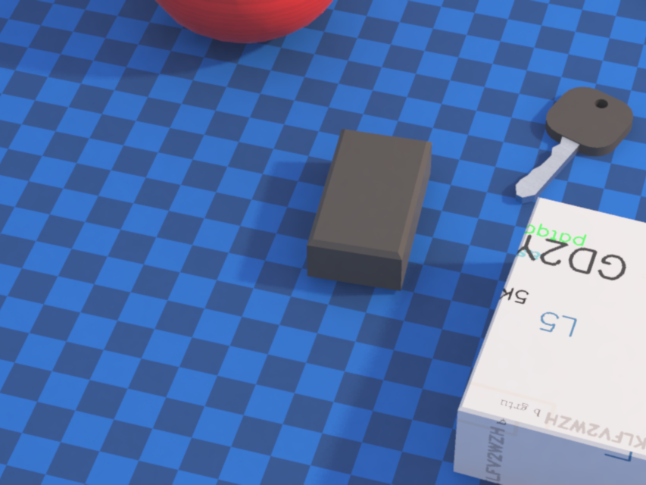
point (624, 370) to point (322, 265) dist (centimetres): 9
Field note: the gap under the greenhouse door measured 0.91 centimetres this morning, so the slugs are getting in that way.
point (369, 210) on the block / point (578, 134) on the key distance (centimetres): 7
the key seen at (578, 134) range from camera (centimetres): 60
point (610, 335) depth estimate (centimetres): 52
